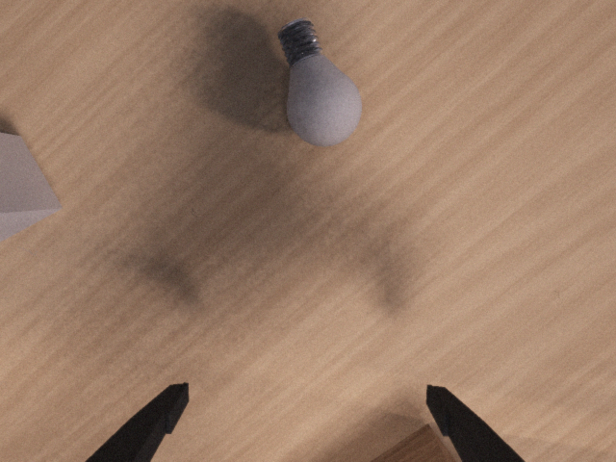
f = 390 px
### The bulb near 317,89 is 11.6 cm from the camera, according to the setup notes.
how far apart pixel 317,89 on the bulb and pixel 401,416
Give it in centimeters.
around 12.3 centimeters

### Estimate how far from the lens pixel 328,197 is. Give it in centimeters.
around 14.3 centimeters

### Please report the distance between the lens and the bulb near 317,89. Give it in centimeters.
11.6 centimeters

